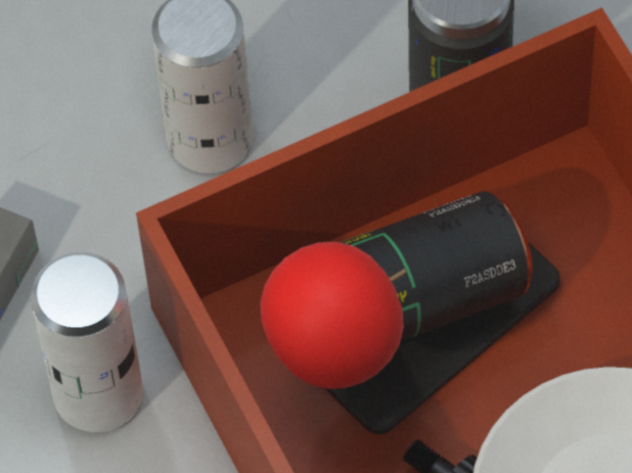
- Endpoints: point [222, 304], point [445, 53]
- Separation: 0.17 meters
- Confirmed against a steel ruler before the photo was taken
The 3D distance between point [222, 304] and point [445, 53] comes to 0.17 meters.
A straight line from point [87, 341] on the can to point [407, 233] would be 0.17 meters long.
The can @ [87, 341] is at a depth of 1.59 meters.
